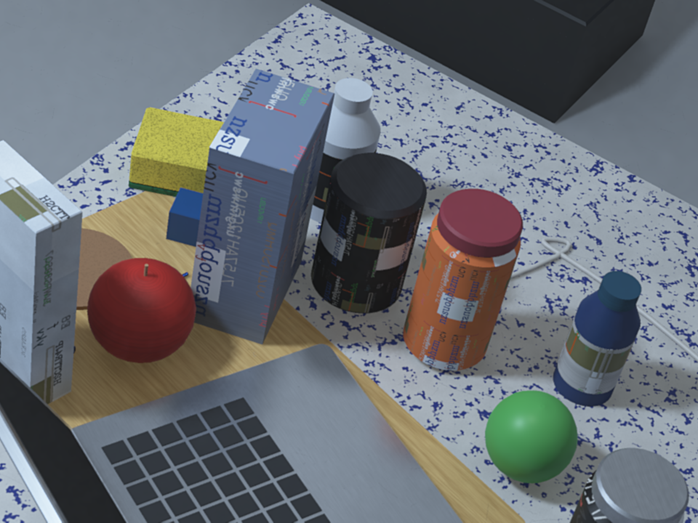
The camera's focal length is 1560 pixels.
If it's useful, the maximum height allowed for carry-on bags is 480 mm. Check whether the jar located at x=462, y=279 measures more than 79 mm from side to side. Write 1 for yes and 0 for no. 0
